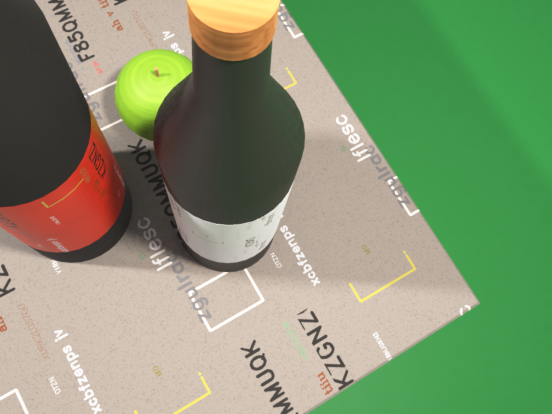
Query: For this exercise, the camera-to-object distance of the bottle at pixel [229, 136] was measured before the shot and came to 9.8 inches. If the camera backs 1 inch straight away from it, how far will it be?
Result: 10.8 inches
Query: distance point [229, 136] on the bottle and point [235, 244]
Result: 5 inches
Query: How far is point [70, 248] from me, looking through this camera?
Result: 16.1 inches
